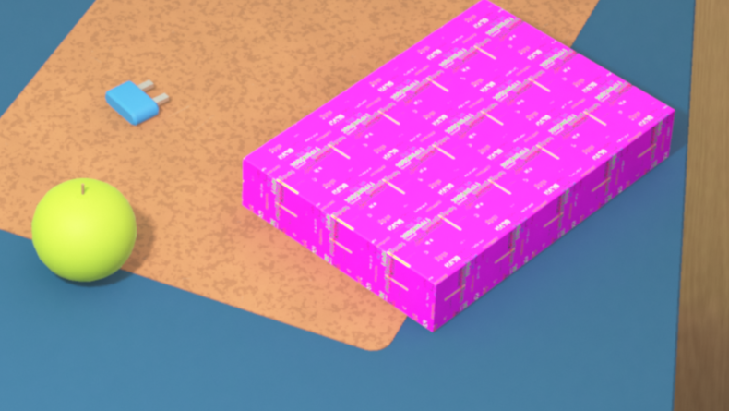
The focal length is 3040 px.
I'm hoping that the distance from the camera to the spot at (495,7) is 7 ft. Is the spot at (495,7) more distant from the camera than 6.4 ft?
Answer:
Yes.
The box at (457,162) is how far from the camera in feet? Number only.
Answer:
8.1
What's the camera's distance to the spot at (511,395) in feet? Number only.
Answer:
7.7
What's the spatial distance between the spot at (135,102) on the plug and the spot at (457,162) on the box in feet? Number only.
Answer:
1
